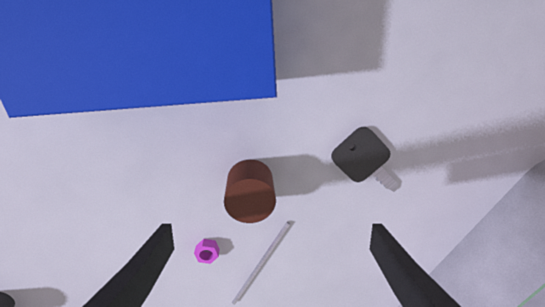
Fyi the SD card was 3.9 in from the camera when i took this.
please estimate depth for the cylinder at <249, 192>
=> Roughly 5 in.
